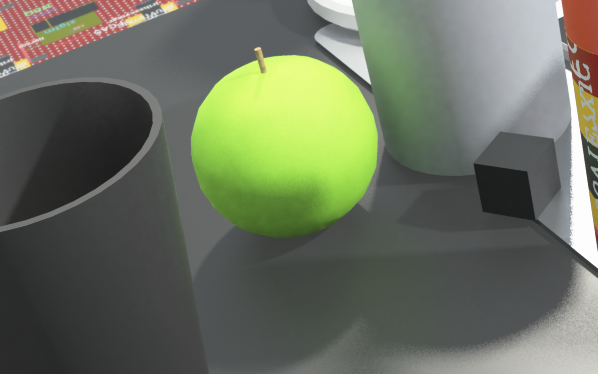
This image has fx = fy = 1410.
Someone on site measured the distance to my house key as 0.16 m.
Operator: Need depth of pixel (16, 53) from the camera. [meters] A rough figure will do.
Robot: 2.72 m
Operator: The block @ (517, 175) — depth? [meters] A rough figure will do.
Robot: 0.53 m
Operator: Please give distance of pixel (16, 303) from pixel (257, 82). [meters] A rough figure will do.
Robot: 0.15 m
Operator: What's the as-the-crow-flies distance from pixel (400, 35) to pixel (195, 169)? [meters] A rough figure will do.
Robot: 0.1 m
